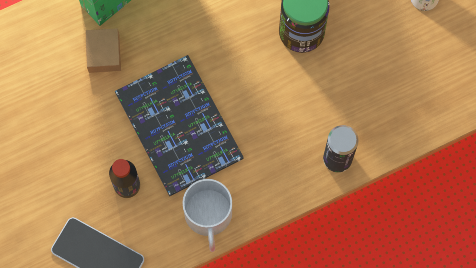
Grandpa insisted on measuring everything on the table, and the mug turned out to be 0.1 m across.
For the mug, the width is 0.1 m.
